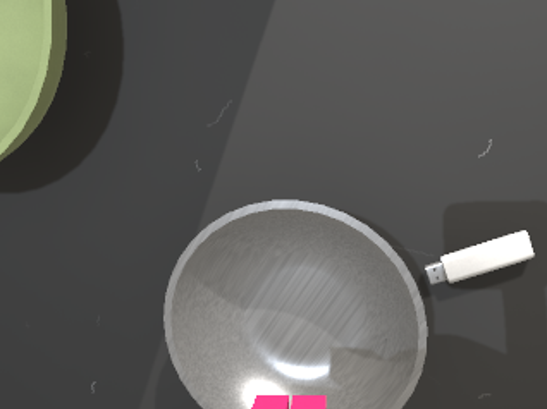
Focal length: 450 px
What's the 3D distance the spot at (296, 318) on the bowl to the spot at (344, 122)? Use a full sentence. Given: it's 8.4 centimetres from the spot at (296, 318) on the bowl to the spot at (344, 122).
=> The straight-line distance between the spot at (296, 318) on the bowl and the spot at (344, 122) is 8.4 centimetres.
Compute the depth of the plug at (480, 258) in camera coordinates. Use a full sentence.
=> The camera is separated from the plug at (480, 258) by 16.4 centimetres.
